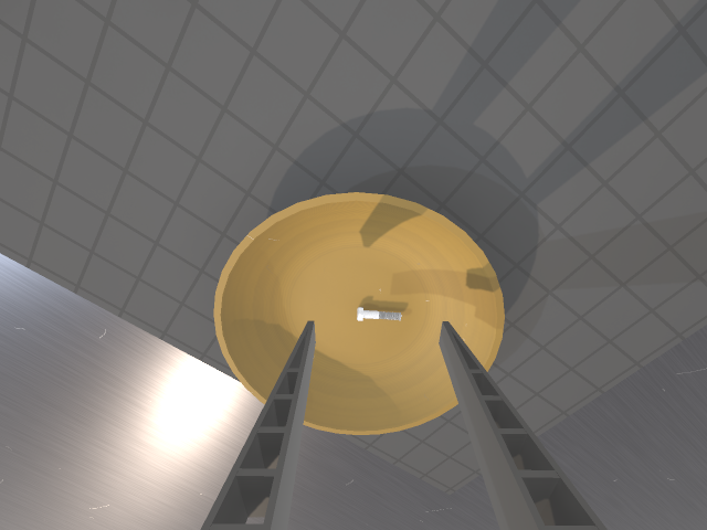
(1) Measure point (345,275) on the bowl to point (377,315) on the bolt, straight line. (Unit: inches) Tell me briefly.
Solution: ~1in
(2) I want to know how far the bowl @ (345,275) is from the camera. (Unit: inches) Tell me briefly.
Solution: Roughly 5.8in from the viewpoint.
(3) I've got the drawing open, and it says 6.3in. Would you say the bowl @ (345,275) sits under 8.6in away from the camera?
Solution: yes
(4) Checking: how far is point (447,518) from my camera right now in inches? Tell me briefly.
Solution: Depth: 9.9in.
